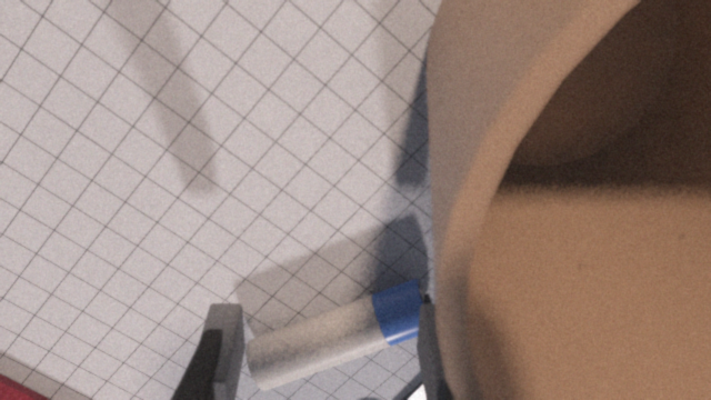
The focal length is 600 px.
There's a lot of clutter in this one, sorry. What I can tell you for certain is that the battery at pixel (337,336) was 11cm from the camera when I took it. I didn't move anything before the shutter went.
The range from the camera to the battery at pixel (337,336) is 11cm.
